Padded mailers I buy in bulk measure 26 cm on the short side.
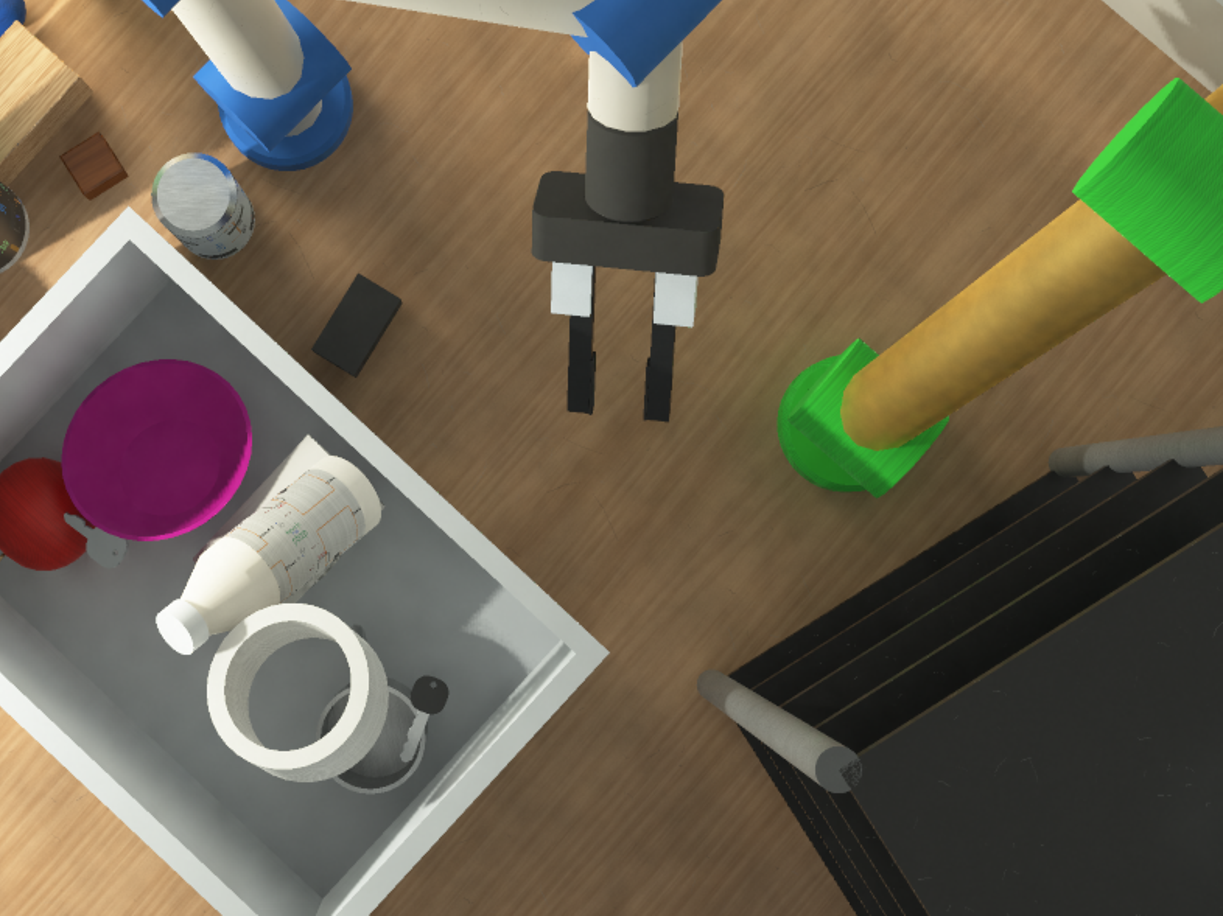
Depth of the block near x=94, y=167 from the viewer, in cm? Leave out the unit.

166

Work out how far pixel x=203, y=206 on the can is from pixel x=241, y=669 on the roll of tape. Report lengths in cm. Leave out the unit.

29

